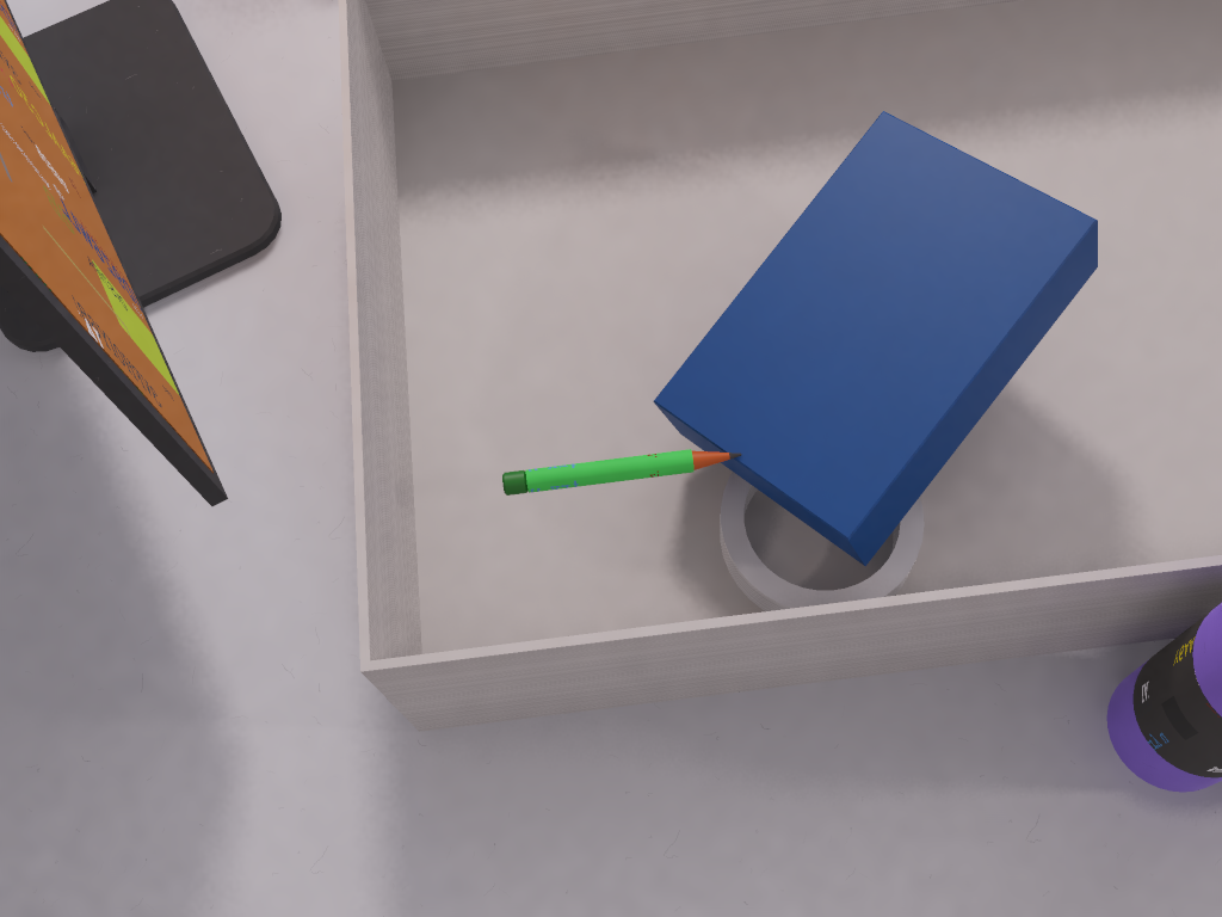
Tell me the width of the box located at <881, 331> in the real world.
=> 12.5 cm
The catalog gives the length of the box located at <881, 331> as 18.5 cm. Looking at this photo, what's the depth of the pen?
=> 58.7 cm
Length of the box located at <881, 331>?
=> 18.5 cm
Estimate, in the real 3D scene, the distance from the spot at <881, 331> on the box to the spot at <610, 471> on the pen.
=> 14 cm
